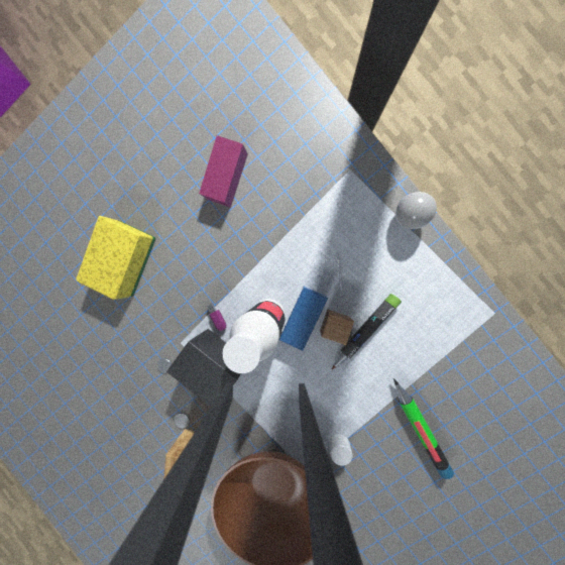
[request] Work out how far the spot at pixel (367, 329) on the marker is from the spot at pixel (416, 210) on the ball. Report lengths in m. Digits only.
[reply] 0.152
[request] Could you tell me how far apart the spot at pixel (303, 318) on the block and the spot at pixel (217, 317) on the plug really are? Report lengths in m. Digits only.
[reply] 0.12
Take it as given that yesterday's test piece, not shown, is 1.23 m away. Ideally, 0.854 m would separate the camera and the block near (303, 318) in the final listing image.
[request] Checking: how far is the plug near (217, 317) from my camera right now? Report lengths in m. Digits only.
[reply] 0.319
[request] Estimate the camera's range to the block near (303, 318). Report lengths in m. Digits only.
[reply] 0.295
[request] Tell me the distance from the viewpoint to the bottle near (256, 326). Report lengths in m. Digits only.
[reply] 0.205
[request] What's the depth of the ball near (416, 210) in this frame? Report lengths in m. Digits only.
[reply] 0.258
